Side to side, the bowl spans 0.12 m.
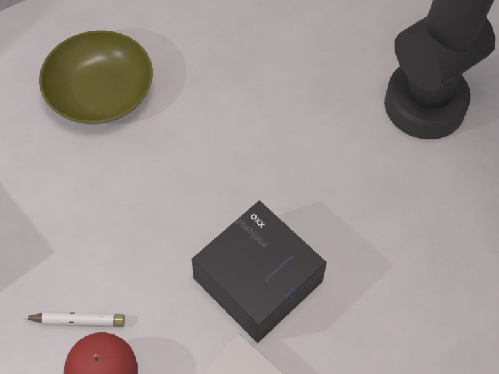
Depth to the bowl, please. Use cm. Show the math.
Actual span ≈ 12.0 cm, as given
Endpoints: (39, 81), (152, 73)
Apparent span = √((152 − 39)² + (81 − 73)²) = 113 px
Focal length ≈ 900 px
Distance = focal length × actual span ÷ apparent span = 900 × 12.0 ÷ 113 = 95.6 cm
